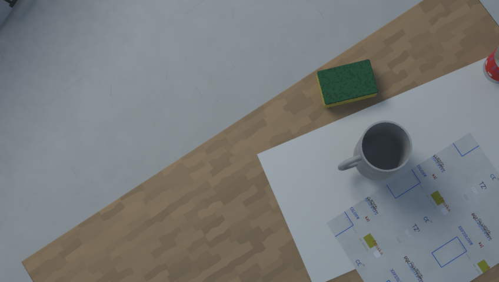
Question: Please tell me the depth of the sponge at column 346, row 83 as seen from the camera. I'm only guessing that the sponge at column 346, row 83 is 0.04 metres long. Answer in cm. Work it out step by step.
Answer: True span: about 9.7 cm
Edge pixels: (320, 90), (374, 77)
Span in the image = sqrt((374 - 320)^2 + (90 - 77)^2) = 56 px
Focal length: about 740 px
Distance from the camera = focal length * true span / span in the image = 740 * 9.7 / 56 = 128.2 cm
